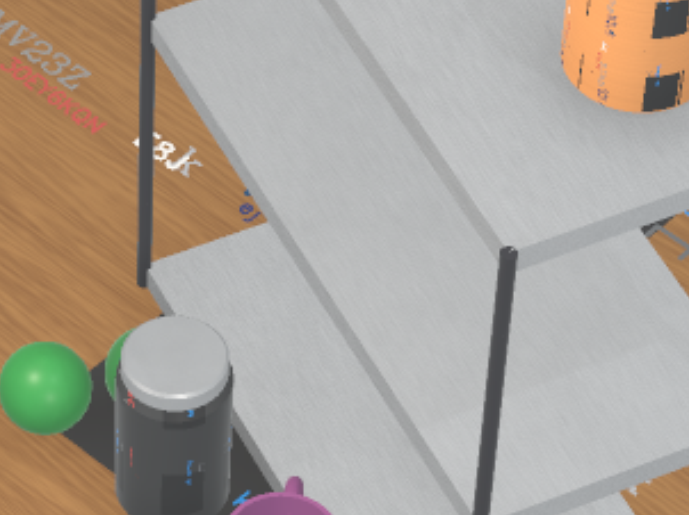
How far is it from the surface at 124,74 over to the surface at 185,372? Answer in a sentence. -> The Euclidean distance from the surface at 124,74 to the surface at 185,372 measures 0.38 meters.
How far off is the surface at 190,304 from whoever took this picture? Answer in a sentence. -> The depth at the surface at 190,304 is 2.87 meters.
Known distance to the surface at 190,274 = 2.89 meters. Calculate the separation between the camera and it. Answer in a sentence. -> The surface at 190,274 sits 2.89 meters from the camera.
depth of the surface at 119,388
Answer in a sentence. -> Along the camera's viewing axis, the surface at 119,388 is 2.71 meters out.
